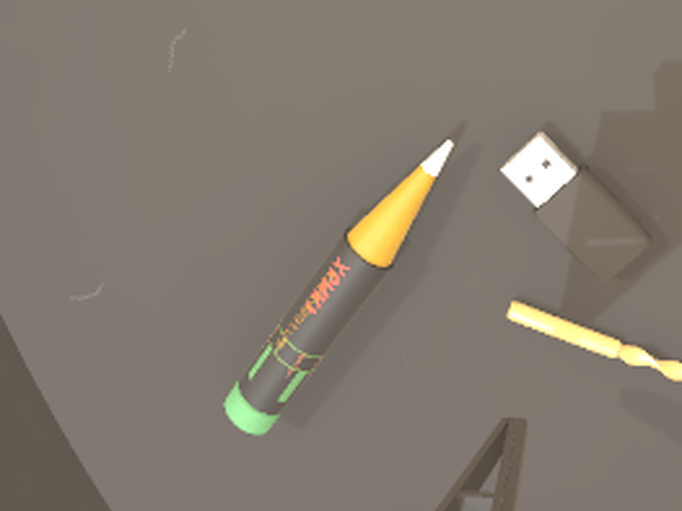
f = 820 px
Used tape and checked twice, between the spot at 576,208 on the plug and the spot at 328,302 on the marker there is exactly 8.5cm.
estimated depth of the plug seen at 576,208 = 23.9cm
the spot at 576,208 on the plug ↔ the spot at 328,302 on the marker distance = 8.5cm
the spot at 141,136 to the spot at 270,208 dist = 5.4cm
